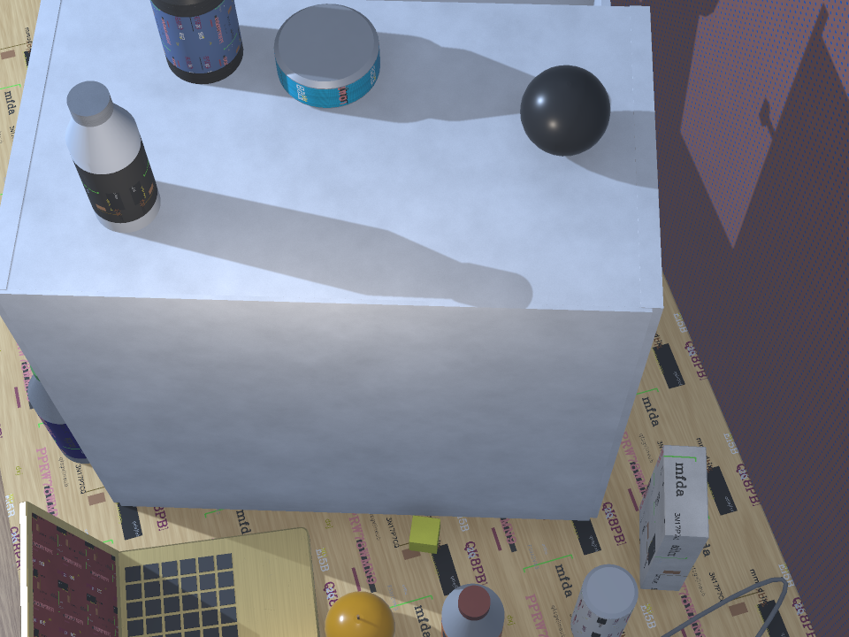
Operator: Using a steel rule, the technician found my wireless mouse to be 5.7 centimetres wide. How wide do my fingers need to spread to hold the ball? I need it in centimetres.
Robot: 6.8
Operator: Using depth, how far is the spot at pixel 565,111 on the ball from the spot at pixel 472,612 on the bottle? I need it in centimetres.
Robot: 49.2
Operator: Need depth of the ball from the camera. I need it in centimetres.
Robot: 107.3
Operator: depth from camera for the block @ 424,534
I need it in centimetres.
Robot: 146.8
